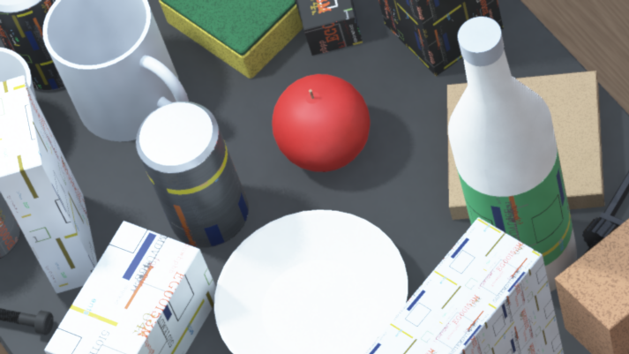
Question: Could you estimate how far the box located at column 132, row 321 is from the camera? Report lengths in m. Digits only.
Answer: 1.97

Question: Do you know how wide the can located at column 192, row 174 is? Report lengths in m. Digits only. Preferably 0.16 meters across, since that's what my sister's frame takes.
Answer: 0.06

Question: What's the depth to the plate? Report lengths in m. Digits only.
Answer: 2.03

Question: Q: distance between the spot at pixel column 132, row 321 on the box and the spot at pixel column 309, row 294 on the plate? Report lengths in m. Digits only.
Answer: 0.15

